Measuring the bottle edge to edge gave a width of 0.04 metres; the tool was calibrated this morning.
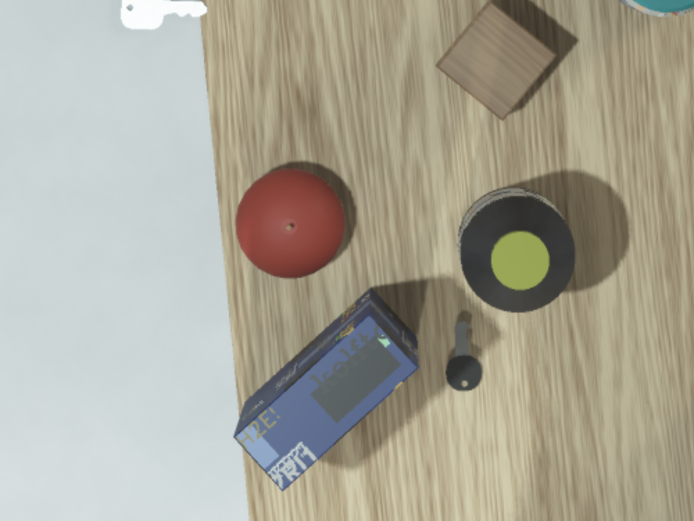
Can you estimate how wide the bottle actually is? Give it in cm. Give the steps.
Actual span = 4.0 cm, as given
So the width is 4.0 cm.
